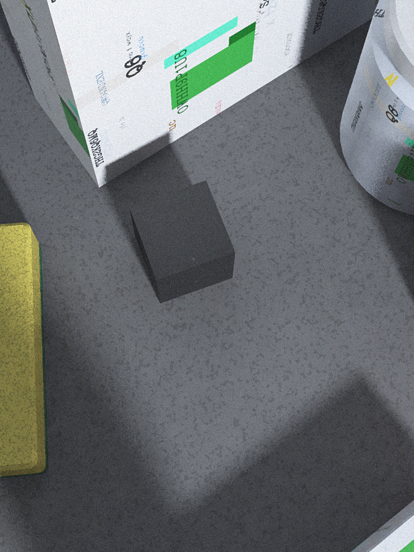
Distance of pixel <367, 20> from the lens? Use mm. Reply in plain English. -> The camera is separated from pixel <367, 20> by 451 millimeters.
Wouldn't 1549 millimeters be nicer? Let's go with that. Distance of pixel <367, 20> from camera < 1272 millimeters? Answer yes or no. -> Yes.
